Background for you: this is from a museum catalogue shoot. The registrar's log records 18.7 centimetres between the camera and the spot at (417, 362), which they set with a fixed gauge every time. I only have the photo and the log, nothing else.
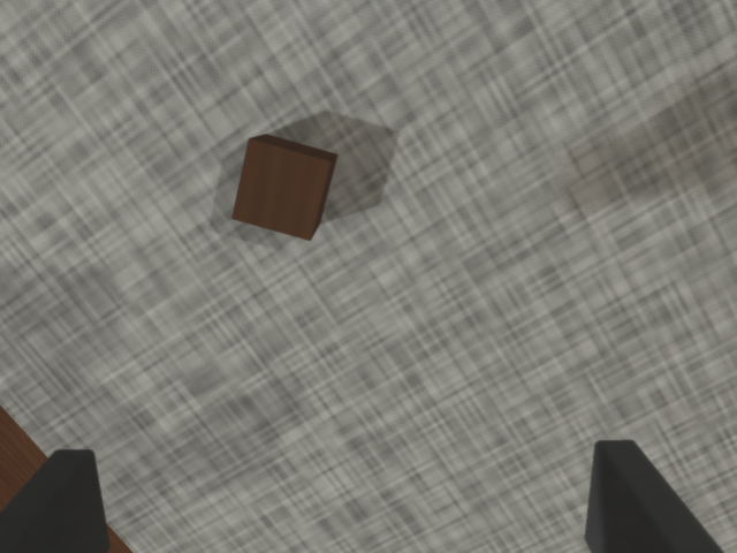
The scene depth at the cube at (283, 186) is 15 centimetres.
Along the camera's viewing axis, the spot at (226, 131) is 16.8 centimetres out.
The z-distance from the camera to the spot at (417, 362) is 18.7 centimetres.
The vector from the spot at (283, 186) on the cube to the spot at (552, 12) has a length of 8.6 centimetres.
